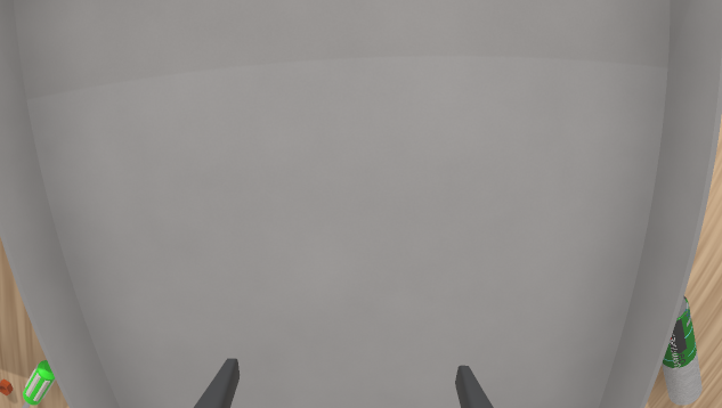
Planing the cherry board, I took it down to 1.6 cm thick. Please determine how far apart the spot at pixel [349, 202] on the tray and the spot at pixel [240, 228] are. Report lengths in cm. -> approximately 4.7 cm
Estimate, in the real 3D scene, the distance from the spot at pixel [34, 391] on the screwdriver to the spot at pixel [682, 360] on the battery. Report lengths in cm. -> approximately 35.6 cm
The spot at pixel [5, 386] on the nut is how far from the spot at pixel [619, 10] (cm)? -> approximately 38.6 cm
